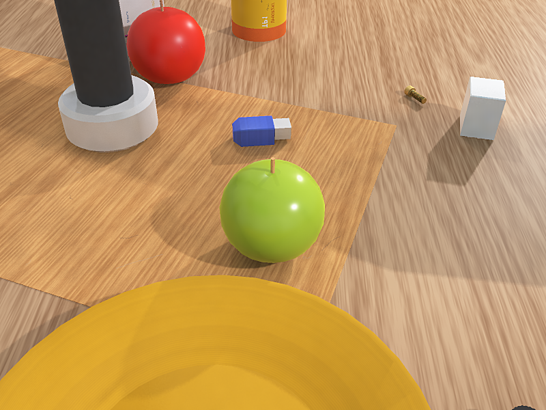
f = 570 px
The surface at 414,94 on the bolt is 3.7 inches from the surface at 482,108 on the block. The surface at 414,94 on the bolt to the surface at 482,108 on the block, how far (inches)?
It's 3.7 inches.
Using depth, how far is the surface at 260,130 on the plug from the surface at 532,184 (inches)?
Straight line: 10.3 inches.
